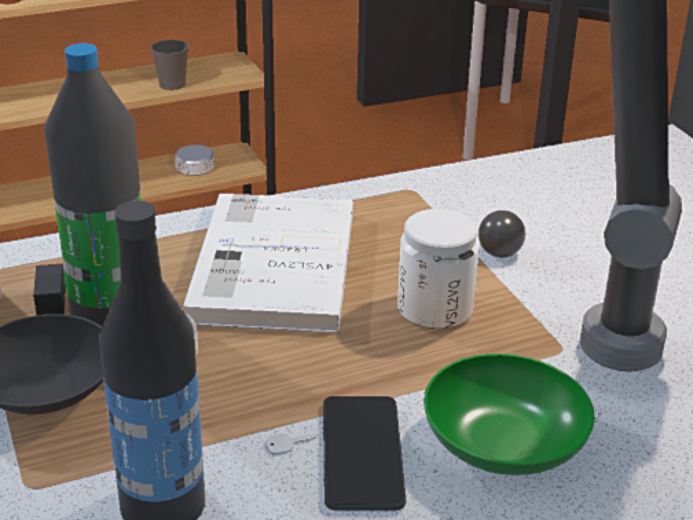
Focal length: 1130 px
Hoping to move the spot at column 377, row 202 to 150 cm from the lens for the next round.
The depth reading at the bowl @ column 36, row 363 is 115.9 cm.
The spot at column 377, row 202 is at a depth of 145.6 cm.
